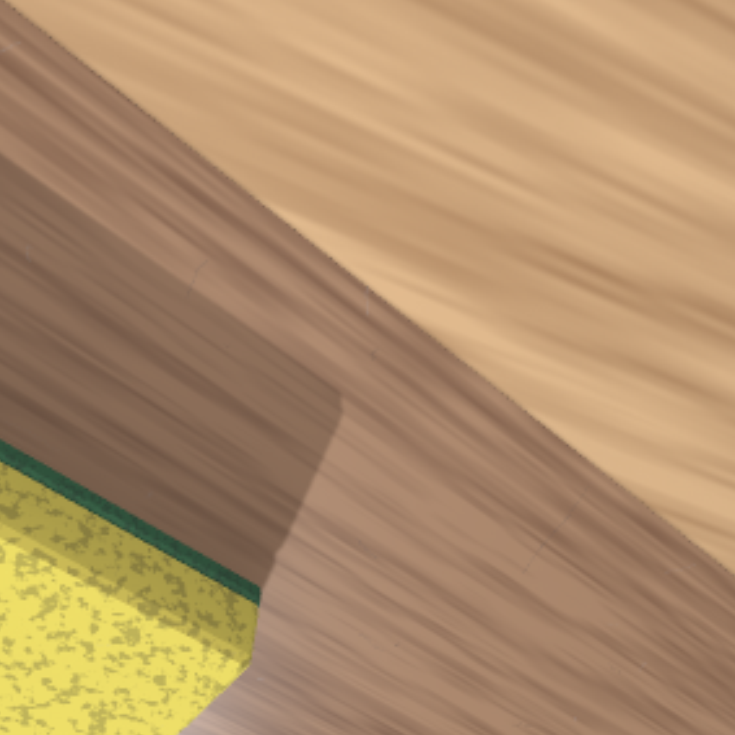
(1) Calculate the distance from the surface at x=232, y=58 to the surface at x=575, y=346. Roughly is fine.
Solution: Approx. 10 cm.
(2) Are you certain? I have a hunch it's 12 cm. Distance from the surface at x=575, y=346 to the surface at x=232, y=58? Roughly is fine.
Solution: Approx. 10 cm.
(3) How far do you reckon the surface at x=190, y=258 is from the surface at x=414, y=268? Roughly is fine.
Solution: Approx. 5 cm.
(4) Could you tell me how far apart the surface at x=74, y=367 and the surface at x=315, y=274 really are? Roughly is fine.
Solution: Approx. 6 cm.
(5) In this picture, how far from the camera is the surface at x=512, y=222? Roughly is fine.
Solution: Approx. 16 cm.
